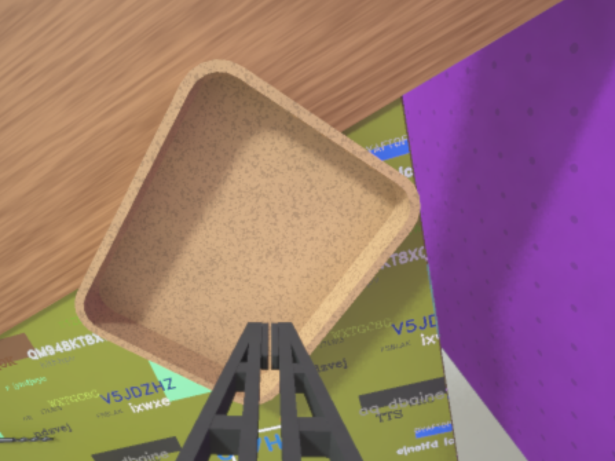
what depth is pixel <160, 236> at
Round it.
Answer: Close to 19 cm.
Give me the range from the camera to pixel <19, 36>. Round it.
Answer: It's 15 cm away.
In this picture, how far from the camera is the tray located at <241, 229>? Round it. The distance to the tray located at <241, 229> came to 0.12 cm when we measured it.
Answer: It looks closer to 20 cm, so I'd double-check that 0.12 cm.
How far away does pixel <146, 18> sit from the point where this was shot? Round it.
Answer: Roughly 16 cm from the viewpoint.
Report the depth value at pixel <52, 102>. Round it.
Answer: Around 17 cm.
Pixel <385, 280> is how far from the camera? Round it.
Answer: 23 cm or so.
